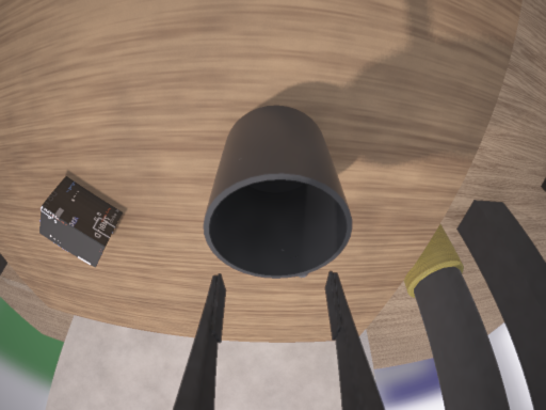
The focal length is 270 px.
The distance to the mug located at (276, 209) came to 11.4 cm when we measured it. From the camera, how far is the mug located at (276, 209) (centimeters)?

11.4 cm

